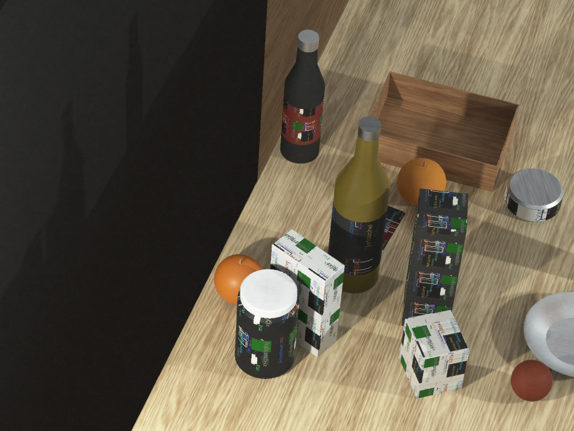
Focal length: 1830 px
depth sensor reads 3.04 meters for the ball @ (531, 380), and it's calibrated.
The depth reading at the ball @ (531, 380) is 3.04 meters.
